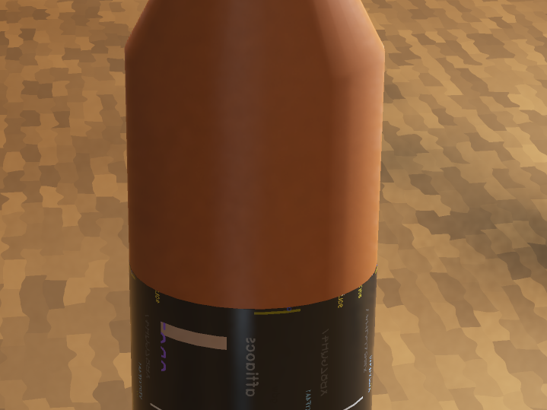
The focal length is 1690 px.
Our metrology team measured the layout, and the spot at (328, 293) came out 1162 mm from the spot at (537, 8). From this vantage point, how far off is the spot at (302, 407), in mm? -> 631 mm.
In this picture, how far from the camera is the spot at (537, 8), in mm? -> 1731 mm.
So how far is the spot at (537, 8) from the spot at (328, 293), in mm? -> 1162 mm.
